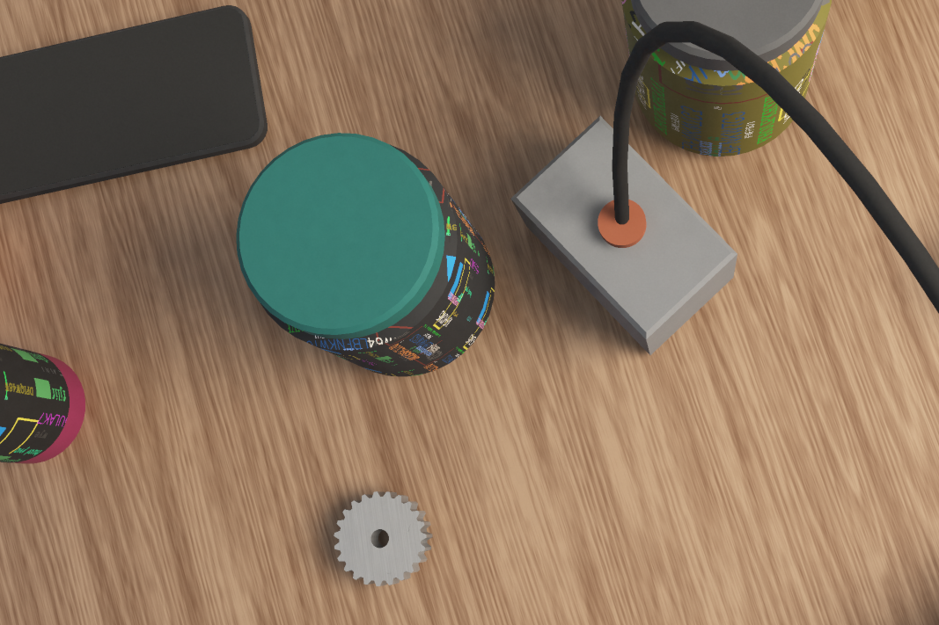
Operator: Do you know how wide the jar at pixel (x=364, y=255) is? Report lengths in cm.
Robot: Around 8.3 cm.
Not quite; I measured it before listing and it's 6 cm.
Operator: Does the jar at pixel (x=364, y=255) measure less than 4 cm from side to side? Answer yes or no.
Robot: No.
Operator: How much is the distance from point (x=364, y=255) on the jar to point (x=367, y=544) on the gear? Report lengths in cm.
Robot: Around 11 cm.
